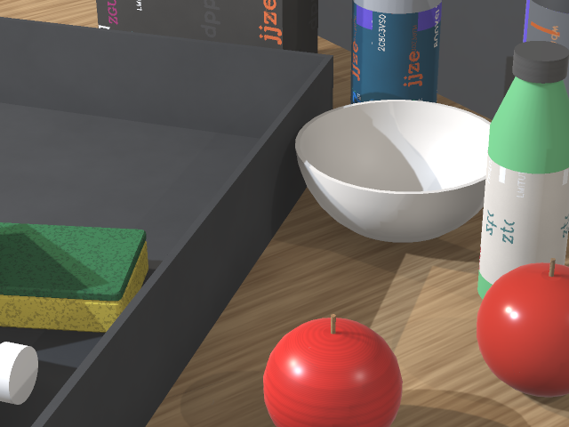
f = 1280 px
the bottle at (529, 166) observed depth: 0.716 m
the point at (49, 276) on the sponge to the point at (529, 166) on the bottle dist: 0.282 m
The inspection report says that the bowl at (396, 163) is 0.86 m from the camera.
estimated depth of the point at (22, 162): 0.897 m
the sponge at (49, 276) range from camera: 0.713 m
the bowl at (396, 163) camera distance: 0.86 m
